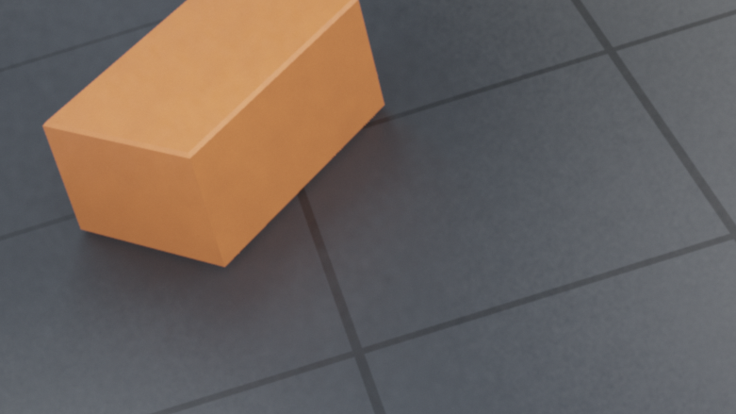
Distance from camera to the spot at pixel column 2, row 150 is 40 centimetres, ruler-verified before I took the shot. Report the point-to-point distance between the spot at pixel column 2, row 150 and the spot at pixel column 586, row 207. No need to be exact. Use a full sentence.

The spot at pixel column 2, row 150 and the spot at pixel column 586, row 207 are 13 centimetres apart.

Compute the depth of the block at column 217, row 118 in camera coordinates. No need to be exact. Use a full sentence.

The distance from the camera to the block at column 217, row 118 is 34 centimetres.

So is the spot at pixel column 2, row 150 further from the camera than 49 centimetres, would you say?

no

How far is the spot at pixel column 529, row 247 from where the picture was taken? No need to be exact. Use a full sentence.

The camera sees the spot at pixel column 529, row 247 at a depth of 34 centimetres.

